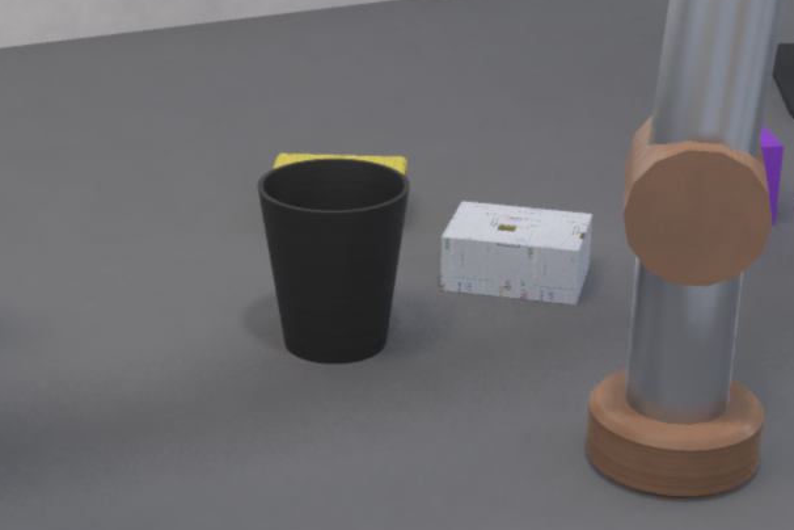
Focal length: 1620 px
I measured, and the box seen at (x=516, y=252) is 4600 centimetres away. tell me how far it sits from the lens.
Roughly 103.8 centimetres. The 4600 centimetres figure must have the wrong number or unit.

